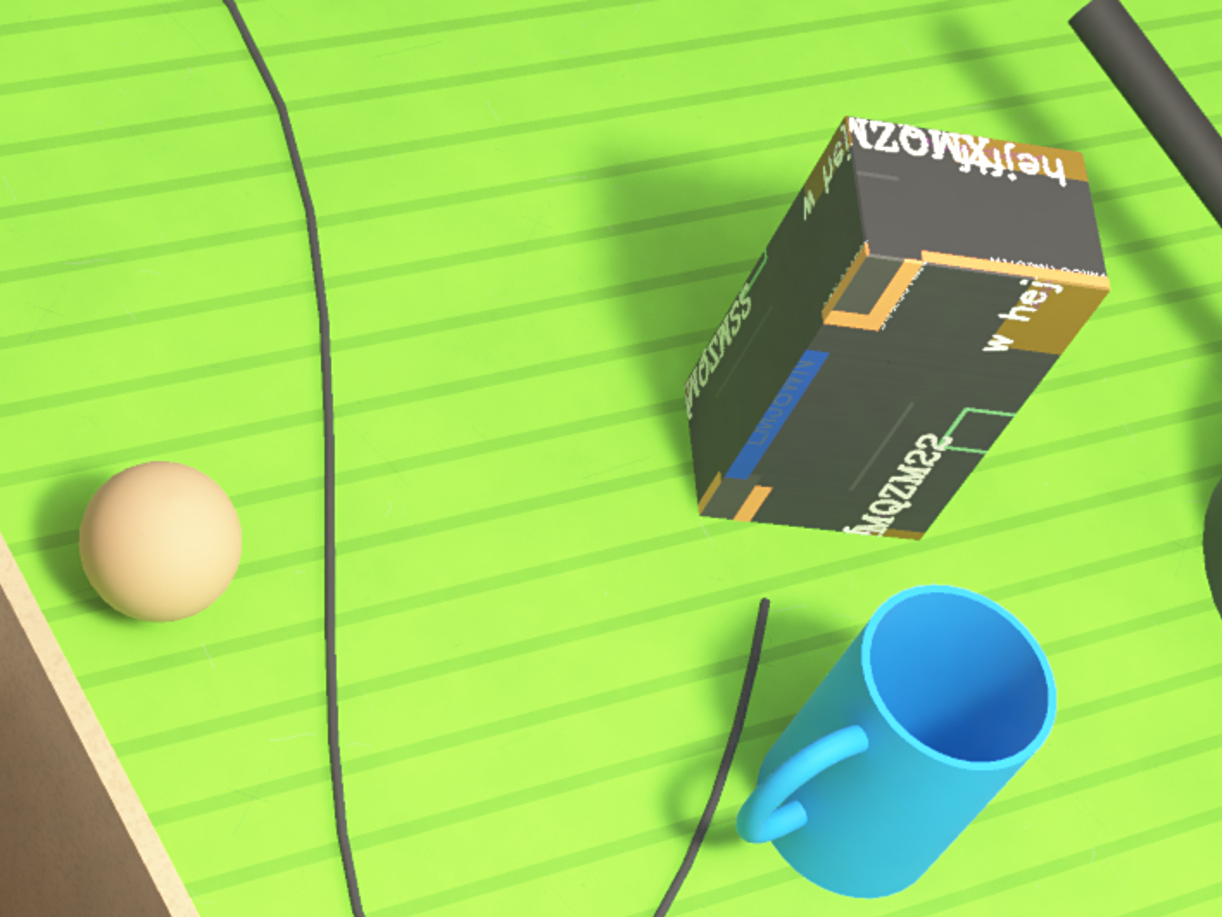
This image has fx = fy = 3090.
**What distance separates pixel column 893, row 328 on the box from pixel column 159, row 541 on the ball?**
About 10.7 inches.

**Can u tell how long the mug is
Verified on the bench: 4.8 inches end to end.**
4.8 inches.

